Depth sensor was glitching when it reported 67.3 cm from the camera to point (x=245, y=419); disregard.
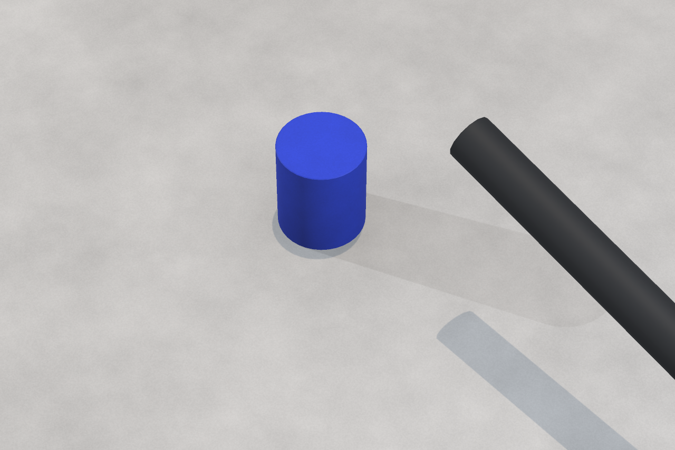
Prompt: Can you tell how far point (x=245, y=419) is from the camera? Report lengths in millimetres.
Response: 835

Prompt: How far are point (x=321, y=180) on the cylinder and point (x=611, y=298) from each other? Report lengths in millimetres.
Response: 167

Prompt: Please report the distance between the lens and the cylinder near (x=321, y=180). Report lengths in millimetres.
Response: 858

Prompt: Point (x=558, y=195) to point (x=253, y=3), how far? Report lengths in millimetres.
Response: 296

